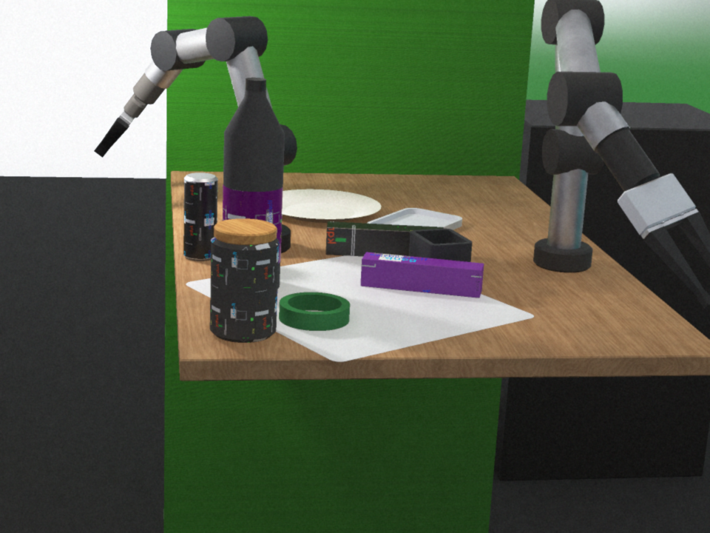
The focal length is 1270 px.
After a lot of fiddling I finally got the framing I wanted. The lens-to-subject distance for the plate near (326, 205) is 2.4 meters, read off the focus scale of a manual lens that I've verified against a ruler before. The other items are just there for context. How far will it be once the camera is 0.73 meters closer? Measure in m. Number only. 1.67
